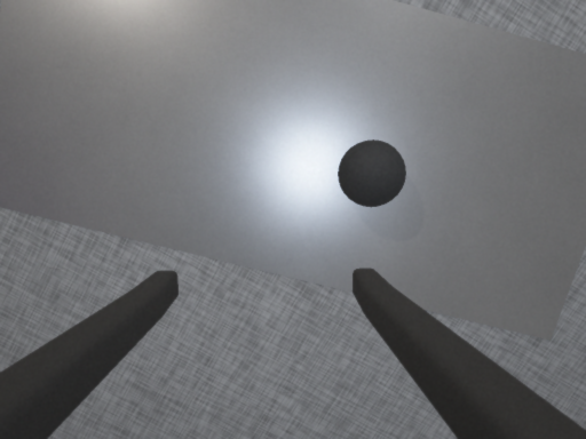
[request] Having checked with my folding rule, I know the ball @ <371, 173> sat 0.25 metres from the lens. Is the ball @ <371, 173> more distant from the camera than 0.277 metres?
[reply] no
